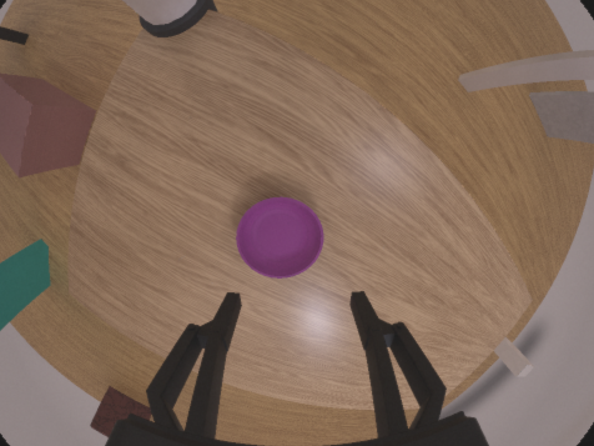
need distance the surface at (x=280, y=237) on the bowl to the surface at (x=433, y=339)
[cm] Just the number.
39
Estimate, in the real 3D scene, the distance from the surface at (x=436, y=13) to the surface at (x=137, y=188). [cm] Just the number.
178
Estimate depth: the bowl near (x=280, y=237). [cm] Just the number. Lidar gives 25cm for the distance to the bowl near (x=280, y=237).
25
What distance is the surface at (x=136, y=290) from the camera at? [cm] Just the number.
26
